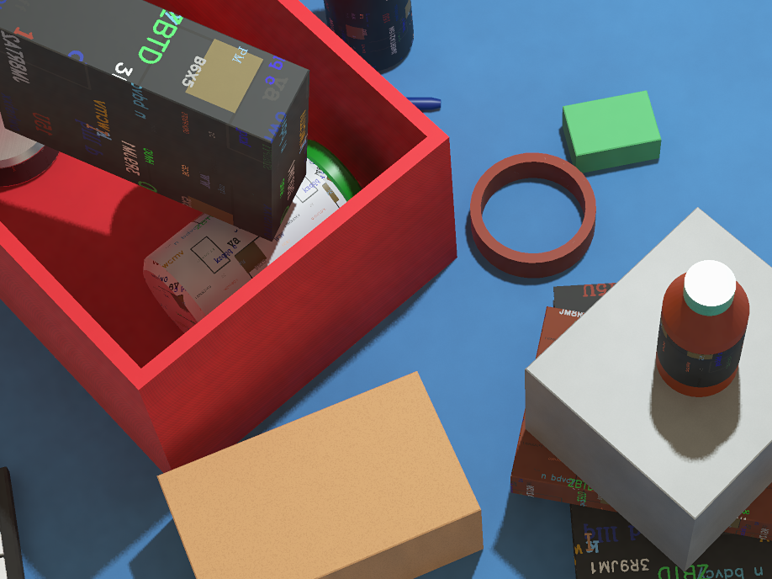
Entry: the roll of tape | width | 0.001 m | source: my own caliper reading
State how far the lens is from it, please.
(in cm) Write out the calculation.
0.001 m can't be right, so I'll go by the picture.
Real size ≈ 9.1 cm
Edges: (470, 215), (595, 215)
Apparent size = 595 - 470 = 125 px
Focal length ≈ 2040 px
Distance from the camera = focal length * real size / apparent size = 2040 * 9.1 / 125 = 148.5 cm
